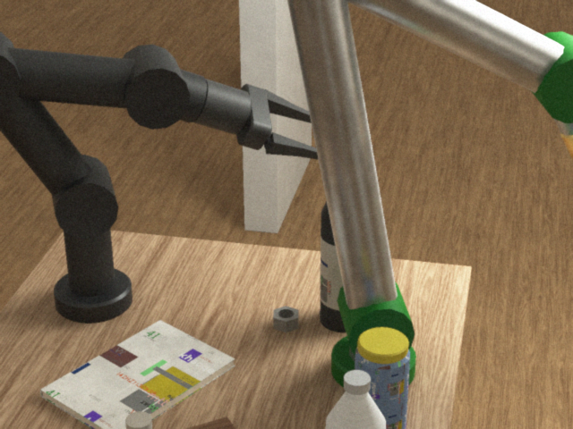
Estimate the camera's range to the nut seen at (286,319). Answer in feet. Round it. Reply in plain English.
Around 6 ft.

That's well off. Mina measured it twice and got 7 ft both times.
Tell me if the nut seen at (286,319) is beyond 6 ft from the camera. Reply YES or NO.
YES

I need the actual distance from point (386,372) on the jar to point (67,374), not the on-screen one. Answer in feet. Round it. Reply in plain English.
Straight line: 2 ft.

